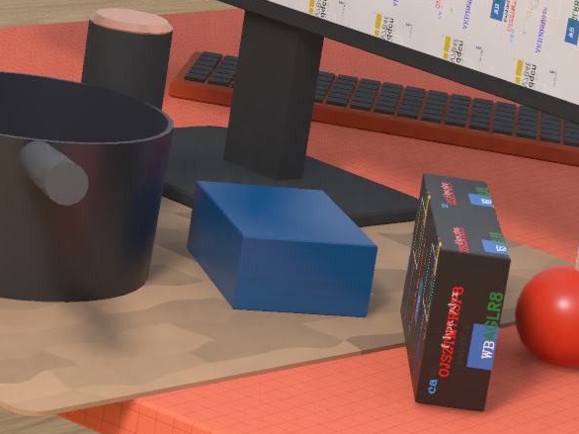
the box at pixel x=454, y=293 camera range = 1.44 m
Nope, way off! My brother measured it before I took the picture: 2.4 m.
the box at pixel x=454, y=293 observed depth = 2.4 m
